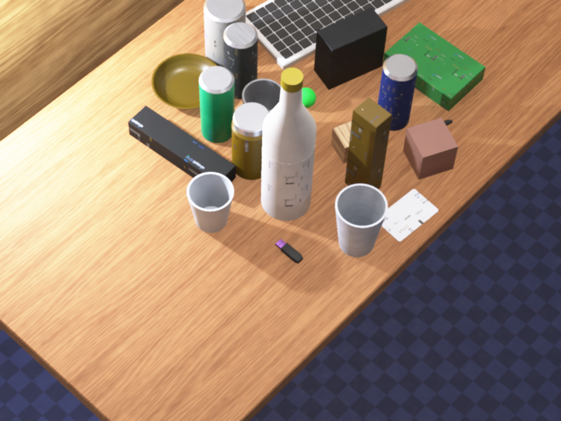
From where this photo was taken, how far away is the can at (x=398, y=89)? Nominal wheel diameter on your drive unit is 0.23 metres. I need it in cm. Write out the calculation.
True span ≈ 5.1 cm
Opposite edges: (380, 90), (413, 94)
Span in pixels = √((413 - 380)² + (94 - 90)²) = 33 px
Focal length ≈ 1360 px
Depth = focal length · true span / span in pixels = 1360 · 5.1 / 33 = 210.2 cm
